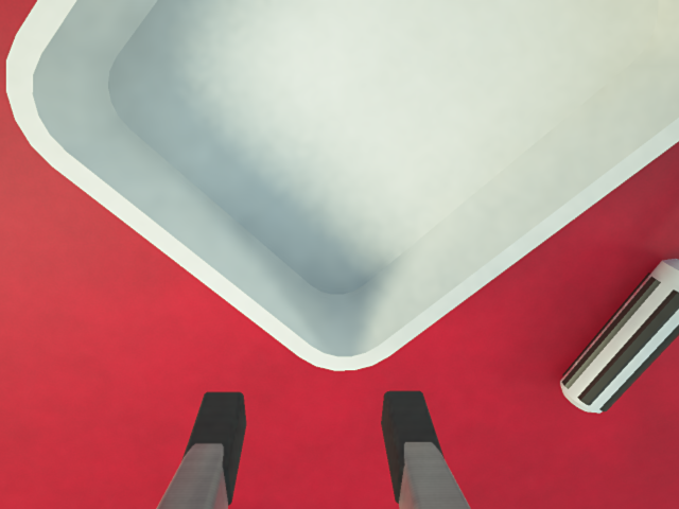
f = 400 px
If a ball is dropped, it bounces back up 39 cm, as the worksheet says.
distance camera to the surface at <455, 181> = 15 cm
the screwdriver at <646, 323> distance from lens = 17 cm
